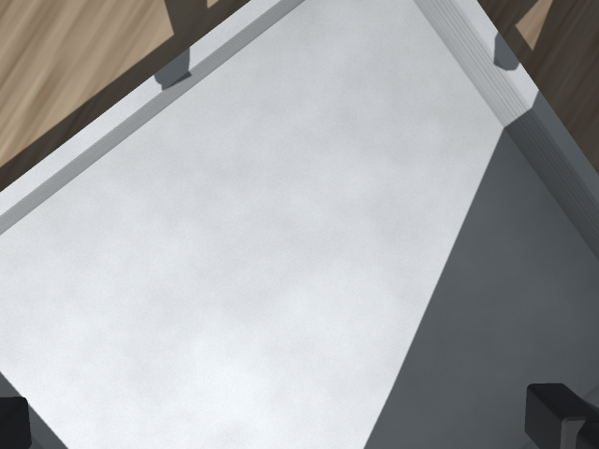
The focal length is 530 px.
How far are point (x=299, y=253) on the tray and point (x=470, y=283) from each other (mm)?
about 94 mm
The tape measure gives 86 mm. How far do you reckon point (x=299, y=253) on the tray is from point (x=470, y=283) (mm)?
86 mm
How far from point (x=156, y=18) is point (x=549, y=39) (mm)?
about 189 mm
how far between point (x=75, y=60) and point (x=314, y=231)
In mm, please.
about 134 mm
